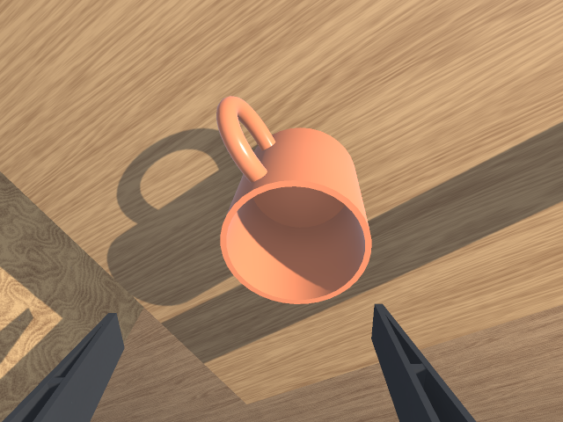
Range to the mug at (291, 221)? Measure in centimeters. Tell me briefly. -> It's 25.3cm away.
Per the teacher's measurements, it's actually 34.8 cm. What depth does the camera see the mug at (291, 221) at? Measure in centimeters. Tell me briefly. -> Depth: 34.8cm.
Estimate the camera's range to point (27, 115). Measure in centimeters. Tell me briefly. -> Depth: 32.1cm.
